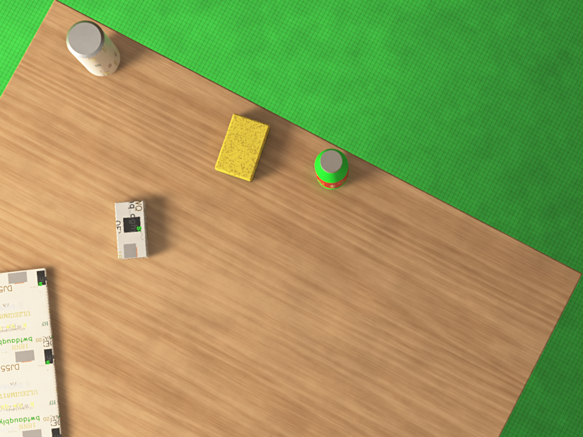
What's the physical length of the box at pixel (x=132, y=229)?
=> roughly 0.08 m
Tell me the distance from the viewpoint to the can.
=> roughly 1.81 m
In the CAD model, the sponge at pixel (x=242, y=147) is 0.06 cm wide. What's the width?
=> That 0.06 cm doesn't fit this picture. I'd estimate 0.06 m.
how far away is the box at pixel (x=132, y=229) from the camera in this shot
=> roughly 1.9 m
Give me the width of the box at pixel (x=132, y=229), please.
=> roughly 0.04 m
